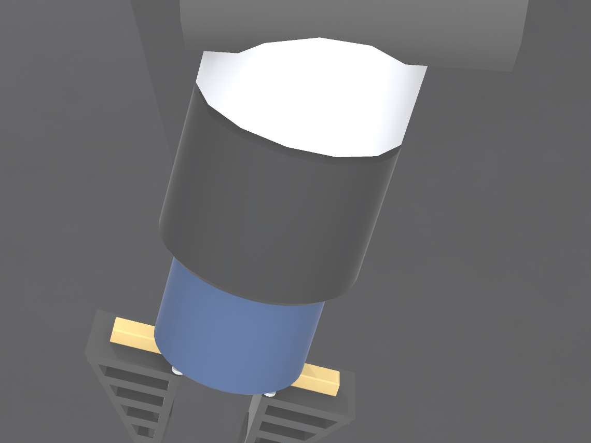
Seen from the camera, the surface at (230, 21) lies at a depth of 45.8 cm.
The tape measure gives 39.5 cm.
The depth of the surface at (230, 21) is 39.5 cm.
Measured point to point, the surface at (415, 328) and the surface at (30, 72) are 25.8 cm apart.
